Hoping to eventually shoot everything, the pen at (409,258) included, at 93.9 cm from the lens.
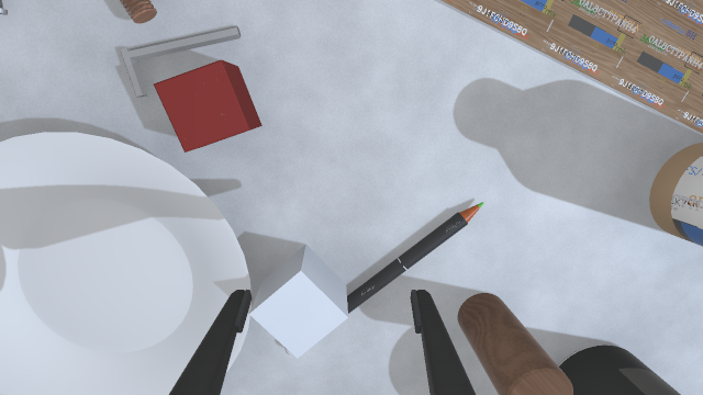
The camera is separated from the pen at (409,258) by 21.6 cm.
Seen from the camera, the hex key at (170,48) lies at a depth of 18.5 cm.
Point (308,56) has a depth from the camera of 19.4 cm.
